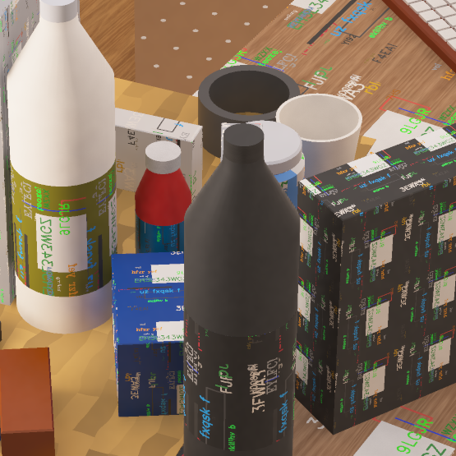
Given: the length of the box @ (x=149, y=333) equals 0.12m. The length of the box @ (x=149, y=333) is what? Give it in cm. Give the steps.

Real size = 12.0 cm (from the question)
No estimate is needed, so the answer is 12.0 cm.
